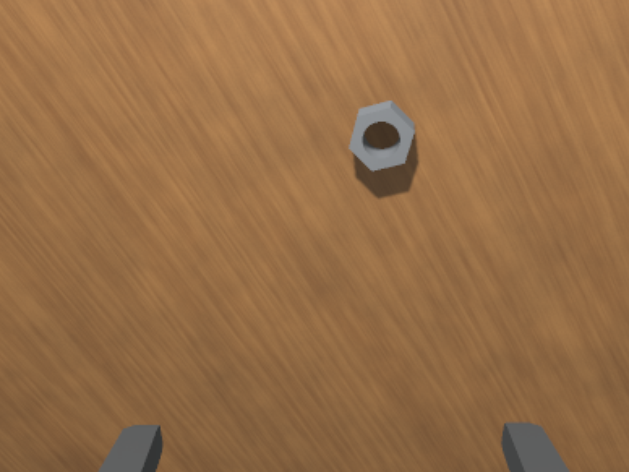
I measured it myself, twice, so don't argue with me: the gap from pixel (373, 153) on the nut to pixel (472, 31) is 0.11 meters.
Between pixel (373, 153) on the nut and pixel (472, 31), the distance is 0.11 meters.
